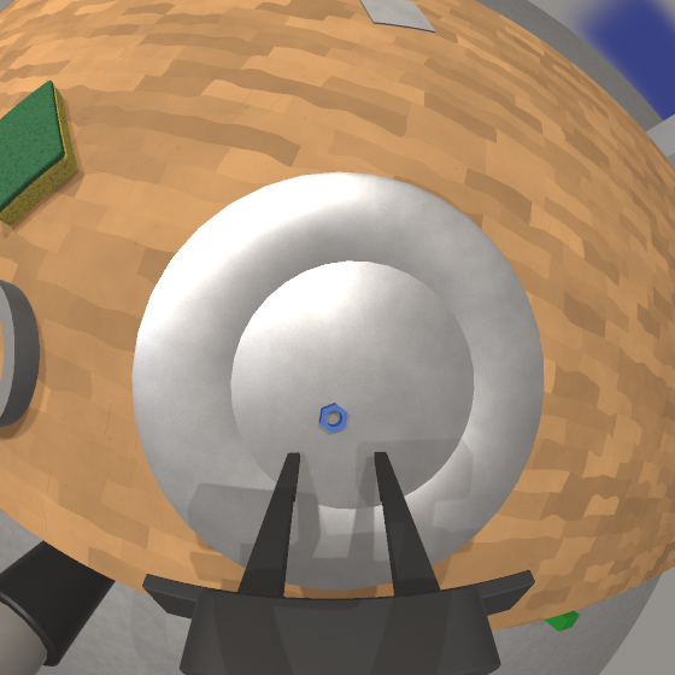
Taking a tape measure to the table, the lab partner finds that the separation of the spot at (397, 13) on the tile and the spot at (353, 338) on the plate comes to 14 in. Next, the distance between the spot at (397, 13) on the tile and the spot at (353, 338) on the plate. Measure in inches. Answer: I get 14 in.
